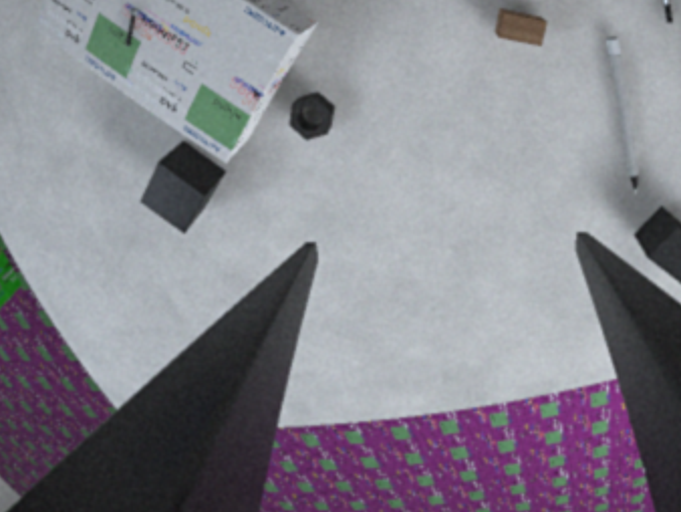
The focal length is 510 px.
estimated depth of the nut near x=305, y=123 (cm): 40.3
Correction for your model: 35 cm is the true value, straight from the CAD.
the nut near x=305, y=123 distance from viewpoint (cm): 35
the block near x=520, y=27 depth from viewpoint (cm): 26.9
